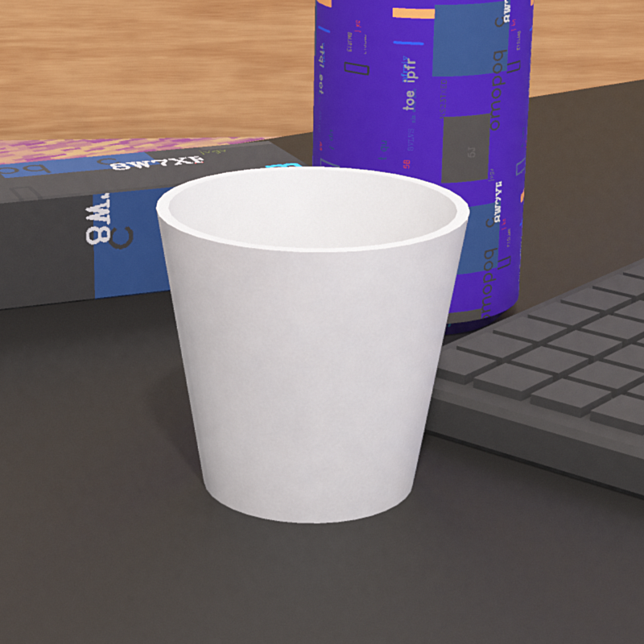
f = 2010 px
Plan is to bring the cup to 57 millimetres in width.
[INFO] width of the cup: 66 millimetres
